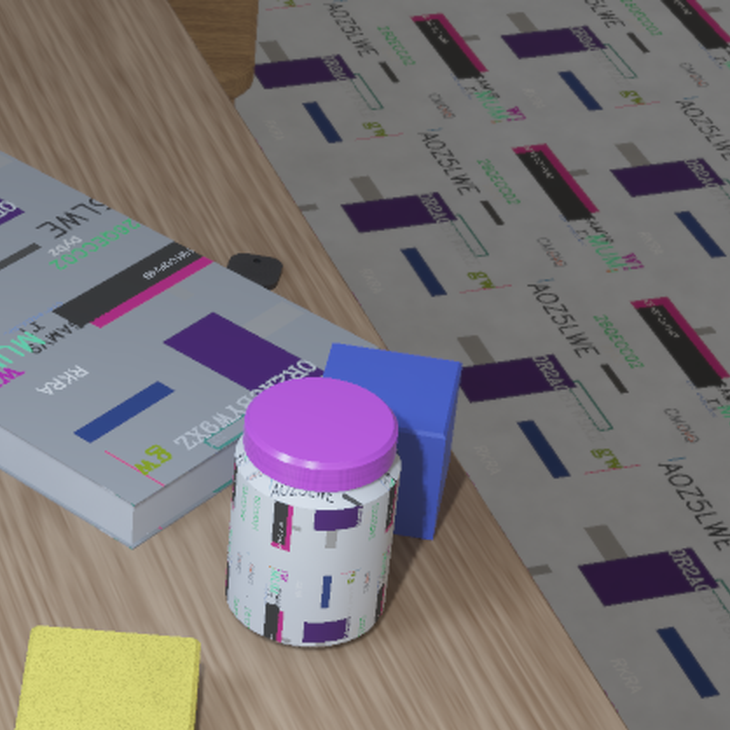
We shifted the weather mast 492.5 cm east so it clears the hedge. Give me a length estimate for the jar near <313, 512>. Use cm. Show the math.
Distance from the camera ≈ 114.1 cm
Edges: (300, 647), (325, 377)
Apparent size = √((325 - 300)² + (647 - 377)²) = 271 px
Focal length ≈ 2770 px
Real size = distance from the camera × apparent size / focal length = 114.1 × 271 / 2770 = 11.2 cm
